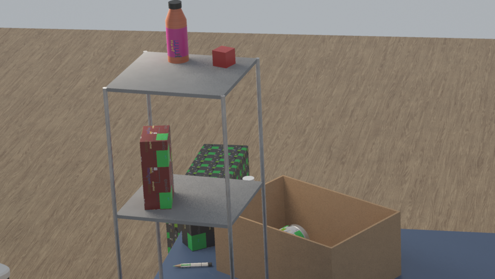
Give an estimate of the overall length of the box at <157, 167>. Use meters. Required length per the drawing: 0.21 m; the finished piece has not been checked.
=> 0.19 m.
